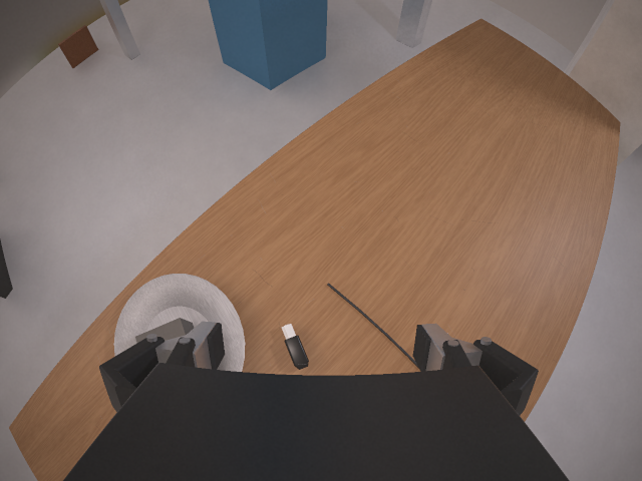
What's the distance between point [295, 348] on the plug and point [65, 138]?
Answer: 2468mm
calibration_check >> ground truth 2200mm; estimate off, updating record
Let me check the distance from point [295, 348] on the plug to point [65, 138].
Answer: 2200mm
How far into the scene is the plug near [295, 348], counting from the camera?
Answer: 285mm
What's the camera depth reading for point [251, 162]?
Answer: 1387mm
